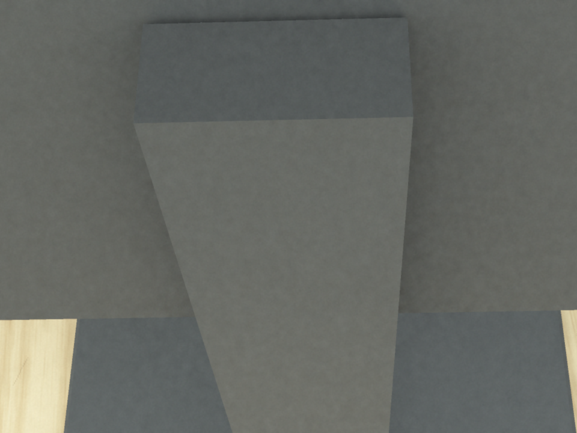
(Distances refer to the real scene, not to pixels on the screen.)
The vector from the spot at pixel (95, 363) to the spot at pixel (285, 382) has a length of 16.8cm.
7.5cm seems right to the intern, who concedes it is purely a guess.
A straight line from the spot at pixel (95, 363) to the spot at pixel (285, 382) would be 16.8cm long.
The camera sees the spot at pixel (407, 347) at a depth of 47.4cm.
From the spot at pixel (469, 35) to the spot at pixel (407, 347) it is 26.4cm.
